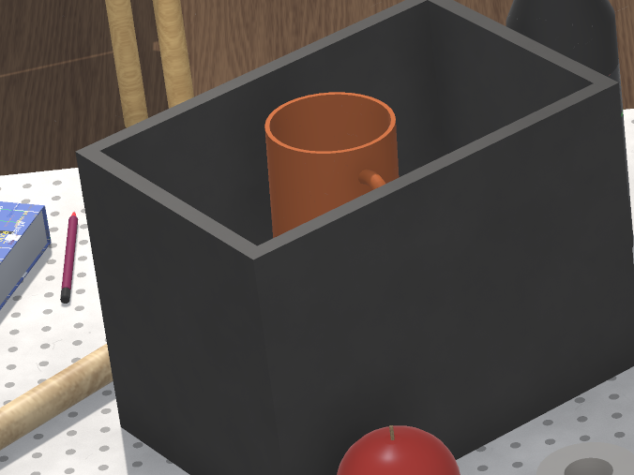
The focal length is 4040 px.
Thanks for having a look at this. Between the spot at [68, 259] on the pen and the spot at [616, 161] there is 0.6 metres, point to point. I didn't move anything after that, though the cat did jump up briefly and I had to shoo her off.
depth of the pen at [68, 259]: 3.74 metres
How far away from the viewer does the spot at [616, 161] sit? 3.39 metres
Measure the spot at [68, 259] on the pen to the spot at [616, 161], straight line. 0.6 metres
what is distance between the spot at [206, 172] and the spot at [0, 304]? 0.35 metres
